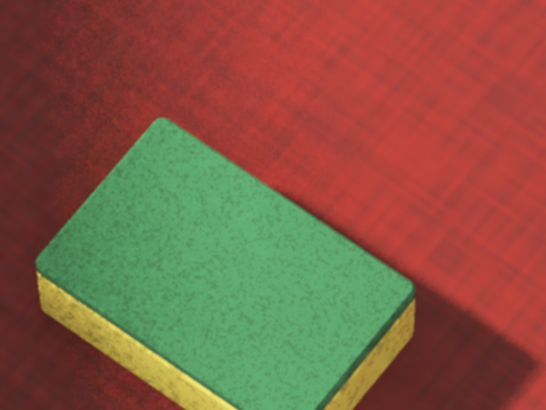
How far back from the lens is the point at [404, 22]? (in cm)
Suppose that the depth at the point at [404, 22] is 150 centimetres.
150 centimeters
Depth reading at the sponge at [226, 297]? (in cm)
142 centimeters
